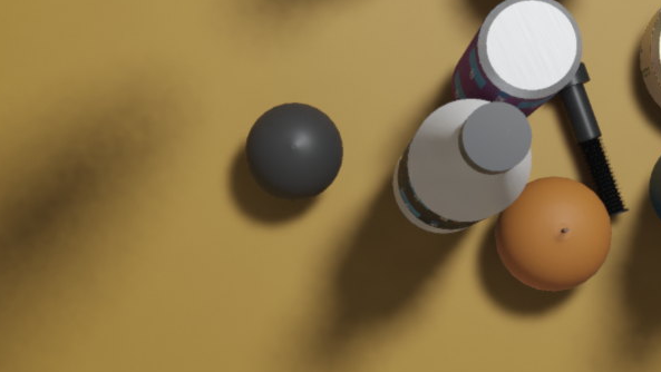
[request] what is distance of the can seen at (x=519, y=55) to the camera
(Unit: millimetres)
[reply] 703mm.
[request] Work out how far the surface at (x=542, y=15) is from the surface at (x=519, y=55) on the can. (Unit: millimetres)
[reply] 23mm.
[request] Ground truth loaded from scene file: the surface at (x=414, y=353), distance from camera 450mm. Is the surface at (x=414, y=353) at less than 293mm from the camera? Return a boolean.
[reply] False
